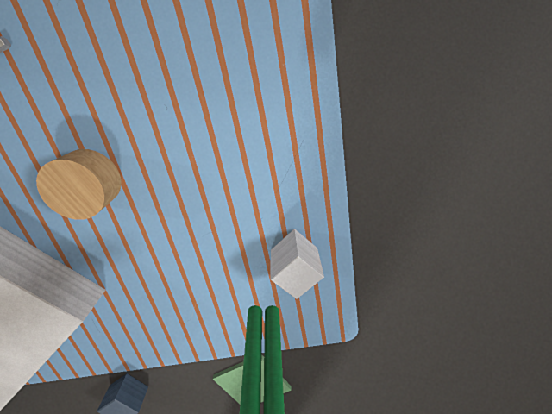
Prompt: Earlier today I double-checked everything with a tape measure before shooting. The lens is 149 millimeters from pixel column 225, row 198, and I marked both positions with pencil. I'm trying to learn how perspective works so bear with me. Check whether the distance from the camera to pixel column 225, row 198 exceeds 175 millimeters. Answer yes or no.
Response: no

